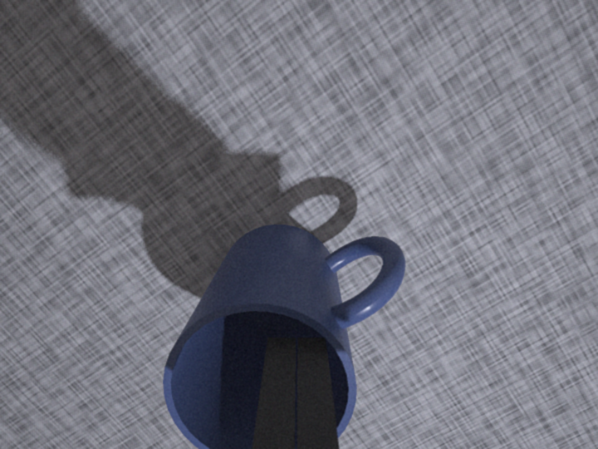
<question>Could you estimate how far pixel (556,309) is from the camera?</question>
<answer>~254 mm</answer>
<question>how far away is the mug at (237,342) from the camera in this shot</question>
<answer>~230 mm</answer>
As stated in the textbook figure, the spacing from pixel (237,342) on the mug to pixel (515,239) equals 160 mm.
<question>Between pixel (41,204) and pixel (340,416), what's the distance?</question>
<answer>~193 mm</answer>
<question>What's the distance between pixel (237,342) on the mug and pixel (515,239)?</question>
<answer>160 mm</answer>
